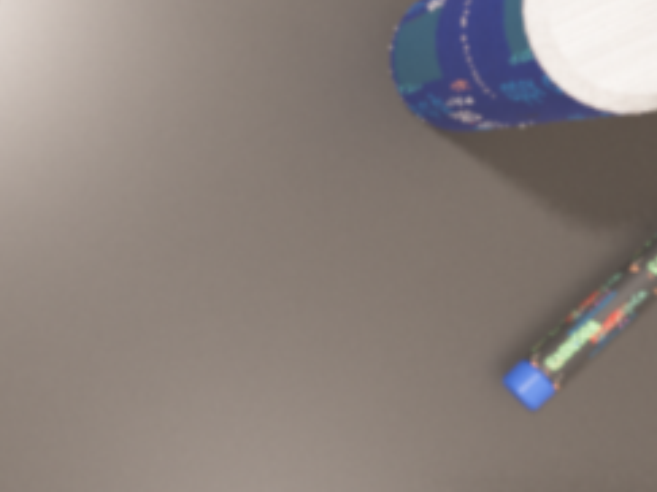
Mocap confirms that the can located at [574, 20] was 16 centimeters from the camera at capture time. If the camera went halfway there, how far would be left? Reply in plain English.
It works out to 8 centimeters.
